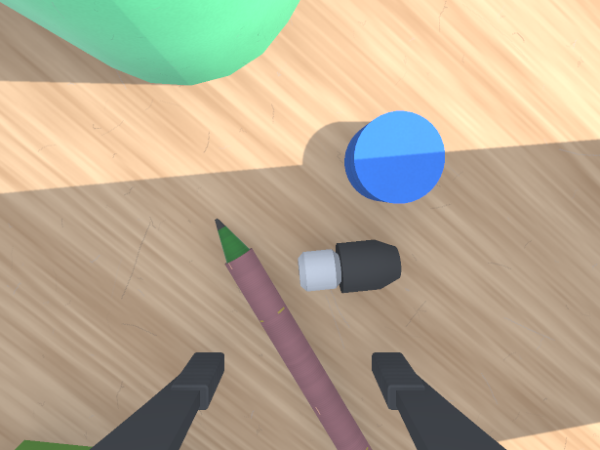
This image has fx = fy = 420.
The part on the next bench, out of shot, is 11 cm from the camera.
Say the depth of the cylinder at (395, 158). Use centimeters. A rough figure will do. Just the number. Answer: 13
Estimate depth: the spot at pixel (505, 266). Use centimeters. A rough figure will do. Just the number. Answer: 16
